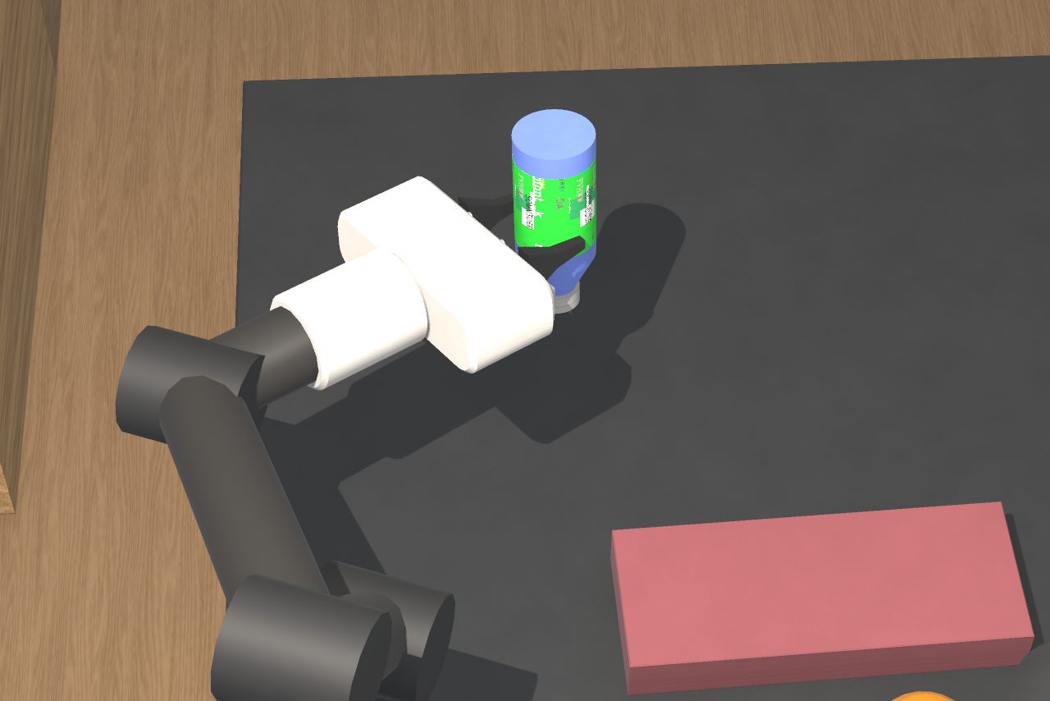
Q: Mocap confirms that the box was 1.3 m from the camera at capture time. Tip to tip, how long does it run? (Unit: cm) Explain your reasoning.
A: Distance from the camera = 130.0 cm (given)
Edges: (617, 612), (1021, 581)
Size in the image = √((1021 - 617)² + (612 - 581)²) = 405 px
Focal length ≈ 2510 px
Real size = distance from the camera · size in the image / focal length = 130.0 · 405 / 2510 = 21.0 cm
